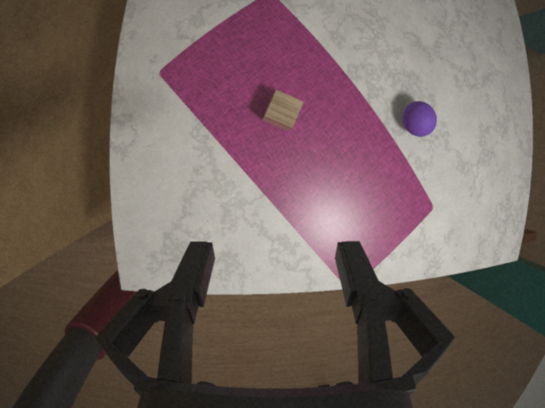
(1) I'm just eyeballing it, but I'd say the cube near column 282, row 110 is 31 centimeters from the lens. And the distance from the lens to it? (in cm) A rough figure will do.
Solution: about 33 centimeters
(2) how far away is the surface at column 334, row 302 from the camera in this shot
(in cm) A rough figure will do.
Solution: about 140 centimeters
